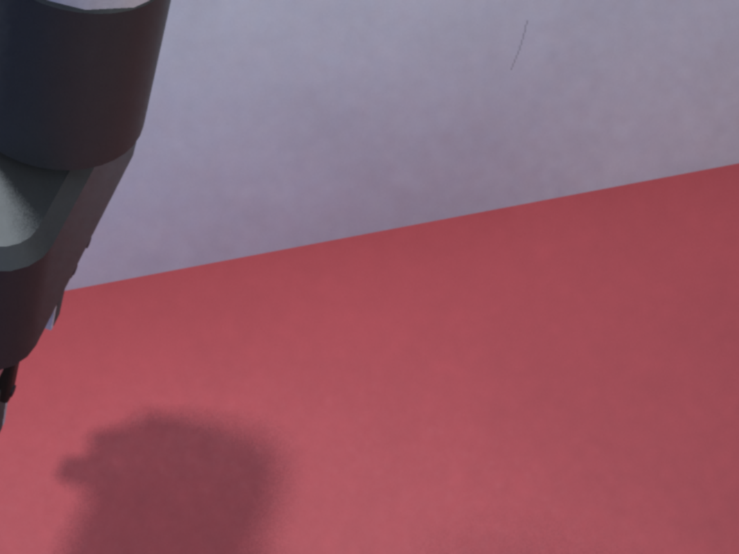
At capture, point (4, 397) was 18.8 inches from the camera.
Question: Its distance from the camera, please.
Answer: 18.8 inches

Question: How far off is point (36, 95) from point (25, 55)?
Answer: Approximately 0.5 inches

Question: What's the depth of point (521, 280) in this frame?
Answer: Approximately 26.7 inches

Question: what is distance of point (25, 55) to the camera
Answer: Approximately 14.6 inches

